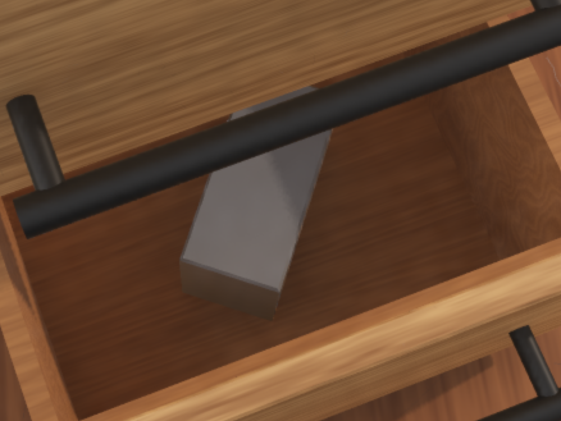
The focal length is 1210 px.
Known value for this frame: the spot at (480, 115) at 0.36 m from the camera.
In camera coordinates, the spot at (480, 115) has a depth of 0.36 m.
